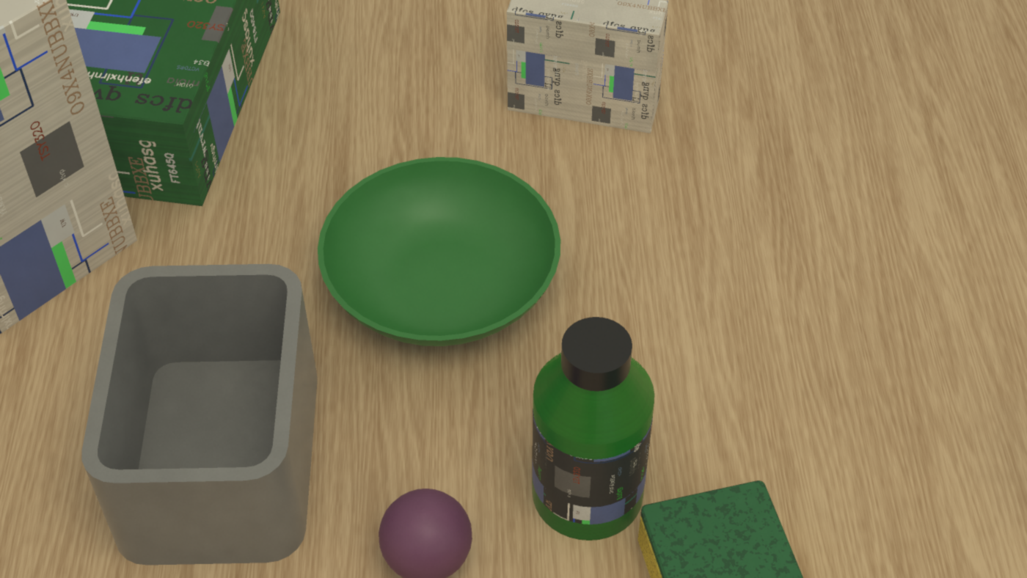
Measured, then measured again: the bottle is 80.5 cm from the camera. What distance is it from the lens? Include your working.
Depth ≈ 80.5 cm (from the question)
So the depth is 80.5 cm.
